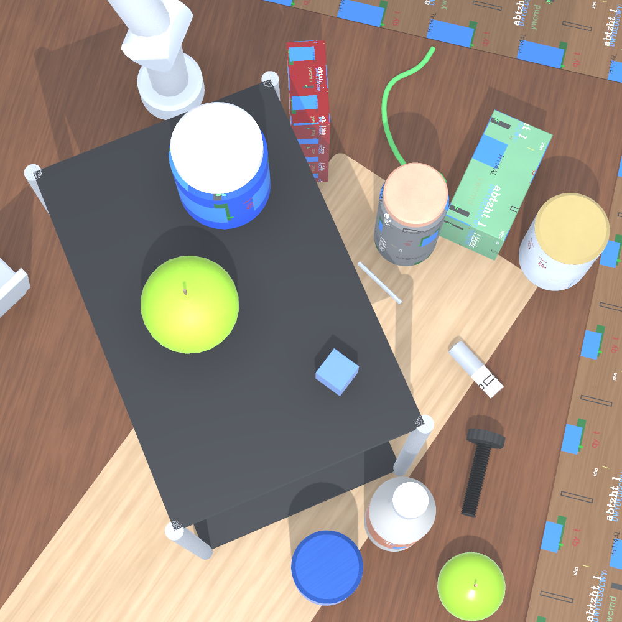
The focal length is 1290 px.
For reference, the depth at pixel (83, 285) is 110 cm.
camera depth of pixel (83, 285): 110 cm
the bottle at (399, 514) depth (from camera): 113 cm
